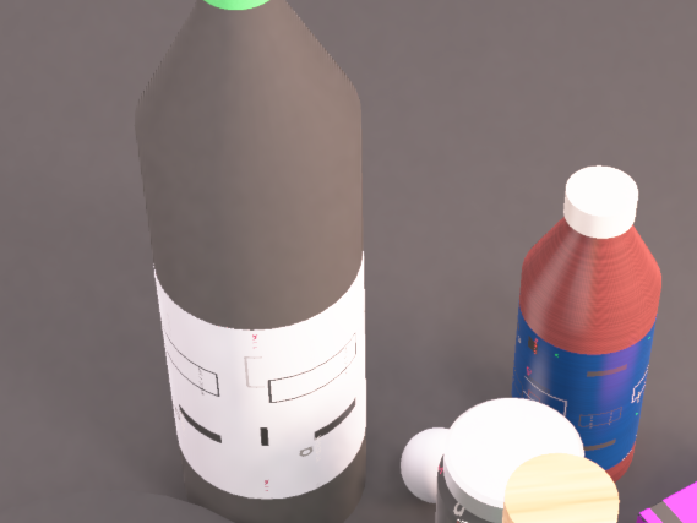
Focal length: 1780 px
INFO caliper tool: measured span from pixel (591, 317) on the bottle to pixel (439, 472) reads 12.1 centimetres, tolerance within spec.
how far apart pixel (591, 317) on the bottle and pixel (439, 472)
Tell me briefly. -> It comes to 12.1 centimetres.
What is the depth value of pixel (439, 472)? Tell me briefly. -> That's 95.7 centimetres.
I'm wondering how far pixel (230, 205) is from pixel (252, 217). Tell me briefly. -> I get 1.3 centimetres.
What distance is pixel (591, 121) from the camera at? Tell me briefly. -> 133 centimetres.
